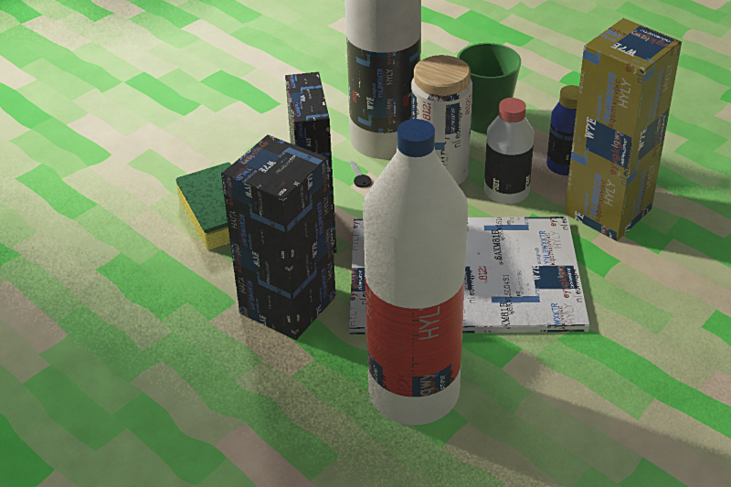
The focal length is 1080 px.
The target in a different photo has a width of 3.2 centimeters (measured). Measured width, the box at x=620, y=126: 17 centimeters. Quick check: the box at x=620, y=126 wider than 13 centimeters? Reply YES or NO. YES
